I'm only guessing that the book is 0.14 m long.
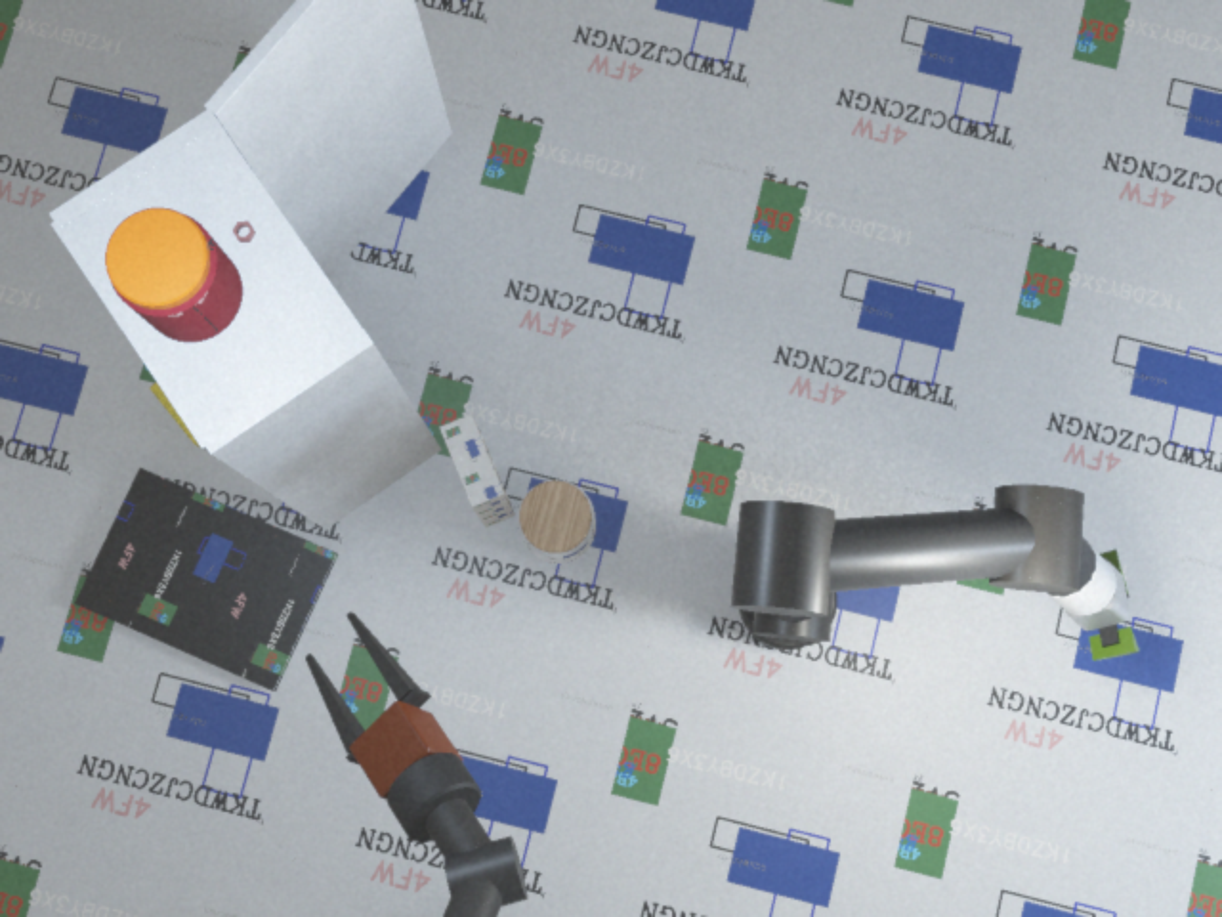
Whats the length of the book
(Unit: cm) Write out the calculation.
Depth ≈ 188.6 cm
Endpoints: (108, 535), (306, 622)
Span in the image = √((306 - 108)² + (622 - 535)²) = 216 px
Focal length ≈ 1660 px
Physical span = depth · span in the image / focal length = 188.6 · 216 / 1660 = 24.5 cm
